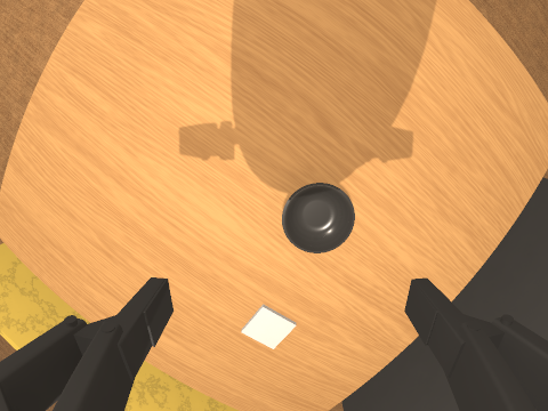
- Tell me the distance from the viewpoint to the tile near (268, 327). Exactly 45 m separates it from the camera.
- That 45 m doesn't fit this picture. I'd estimate 44.8 cm.
